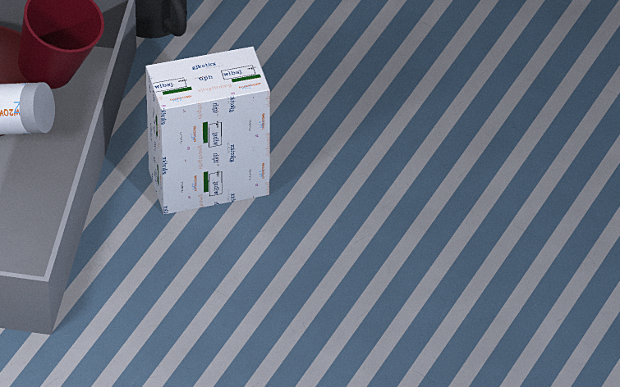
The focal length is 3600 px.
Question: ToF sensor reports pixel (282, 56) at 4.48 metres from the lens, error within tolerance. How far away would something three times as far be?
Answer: That would be 13.44 metres.

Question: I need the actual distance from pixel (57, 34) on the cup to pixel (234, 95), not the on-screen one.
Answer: Straight line: 0.3 metres.

